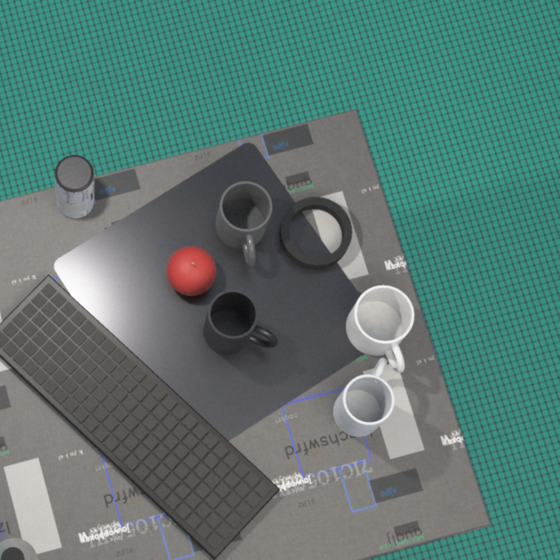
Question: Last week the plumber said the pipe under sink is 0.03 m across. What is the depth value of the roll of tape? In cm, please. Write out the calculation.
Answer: True size ~ 9.8 cm
Edges: (283, 217), (347, 249)
Size in the image = sqrt((347 - 283)**2 + (249 - 217)**2) = 72 px
Focal length ~ 1750 px
Depth = focal length * true size / size in the image = 1750 * 9.8 / 72 = 238.2 cm
